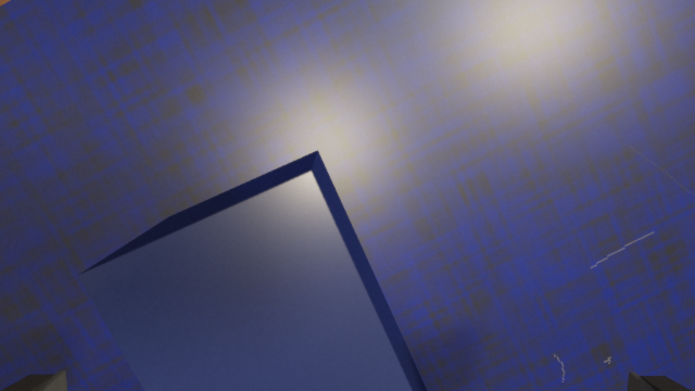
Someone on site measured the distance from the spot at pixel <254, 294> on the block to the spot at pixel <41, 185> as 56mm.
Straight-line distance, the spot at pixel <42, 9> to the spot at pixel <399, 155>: 69mm.
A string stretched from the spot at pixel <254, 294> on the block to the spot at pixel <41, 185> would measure 56mm.
